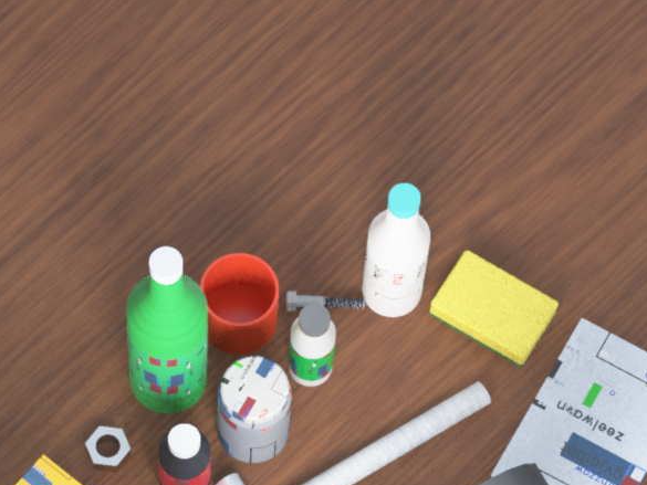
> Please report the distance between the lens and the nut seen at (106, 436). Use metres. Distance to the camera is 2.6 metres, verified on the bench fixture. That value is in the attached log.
2.6
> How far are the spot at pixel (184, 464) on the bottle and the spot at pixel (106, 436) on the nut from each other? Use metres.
0.1
